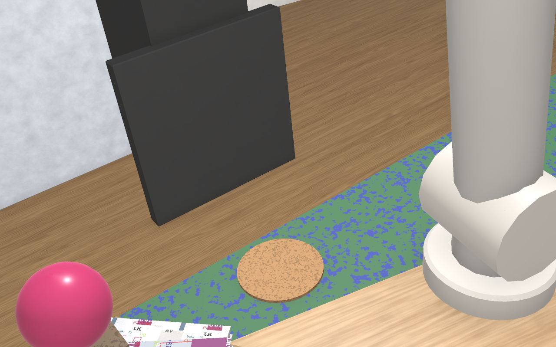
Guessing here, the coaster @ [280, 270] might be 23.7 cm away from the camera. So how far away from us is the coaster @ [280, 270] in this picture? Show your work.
Actual size ≈ 10.0 cm
Edges: (237, 279), (323, 262)
Size in pixels = sqrt((323 - 237)^2 + (279 - 262)^2) = 88 px
Focal length ≈ 590 px
Depth = focal length * actual size / size in pixels = 590 * 10.0 / 88 = 67.0 cm
